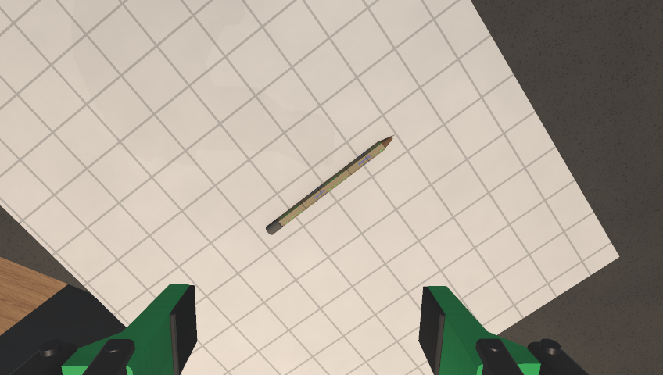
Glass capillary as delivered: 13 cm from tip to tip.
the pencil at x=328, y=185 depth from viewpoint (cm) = 32.6
